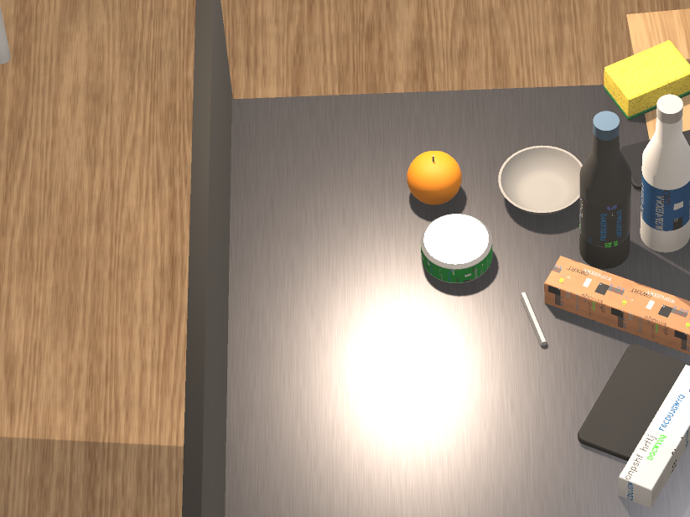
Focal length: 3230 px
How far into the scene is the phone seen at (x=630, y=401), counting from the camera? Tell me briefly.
Roughly 3.71 m from the viewpoint.
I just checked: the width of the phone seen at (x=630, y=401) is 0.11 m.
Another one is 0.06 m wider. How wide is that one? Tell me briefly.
It works out to 0.17 m.
